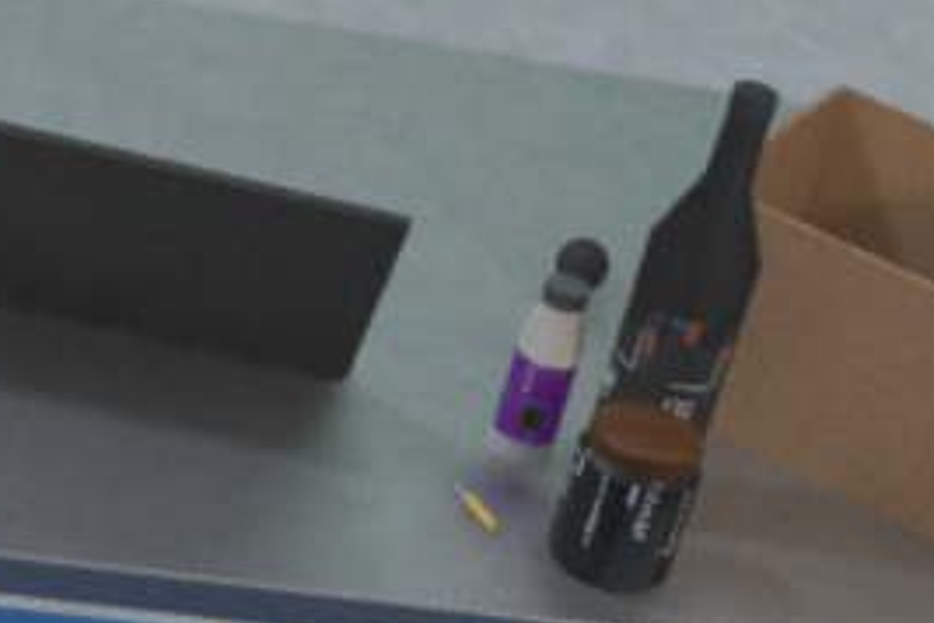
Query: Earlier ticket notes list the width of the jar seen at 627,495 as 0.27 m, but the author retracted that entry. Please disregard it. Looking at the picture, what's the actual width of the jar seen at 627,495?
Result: 0.08 m
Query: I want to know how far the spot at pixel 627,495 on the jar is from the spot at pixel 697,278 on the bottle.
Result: 0.15 m
